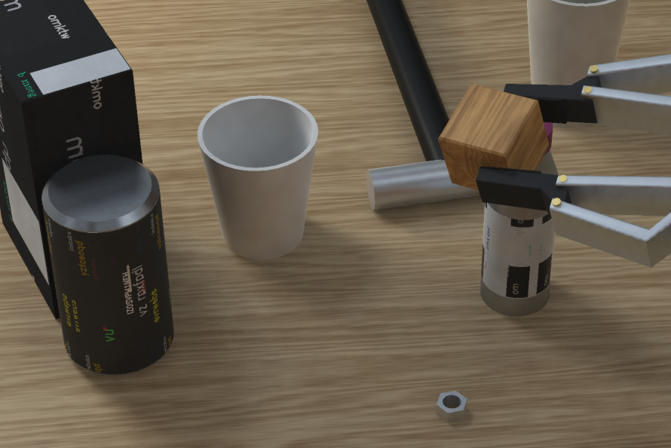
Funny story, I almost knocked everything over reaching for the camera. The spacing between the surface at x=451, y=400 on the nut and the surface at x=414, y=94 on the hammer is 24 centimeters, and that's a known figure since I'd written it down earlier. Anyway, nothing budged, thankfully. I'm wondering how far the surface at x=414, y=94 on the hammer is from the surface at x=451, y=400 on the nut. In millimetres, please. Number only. 240
